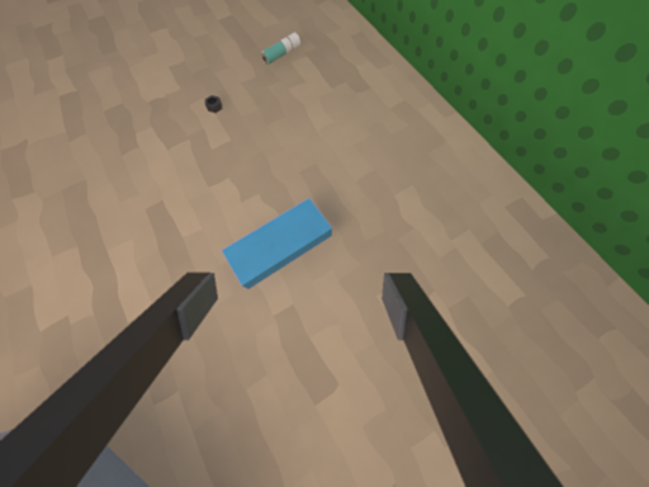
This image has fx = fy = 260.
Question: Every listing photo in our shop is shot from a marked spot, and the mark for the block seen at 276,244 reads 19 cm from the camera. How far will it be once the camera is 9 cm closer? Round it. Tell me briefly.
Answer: Going by the figure you gave, it's 10 cm.

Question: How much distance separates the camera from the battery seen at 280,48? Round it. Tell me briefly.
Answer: It's 27 cm away.

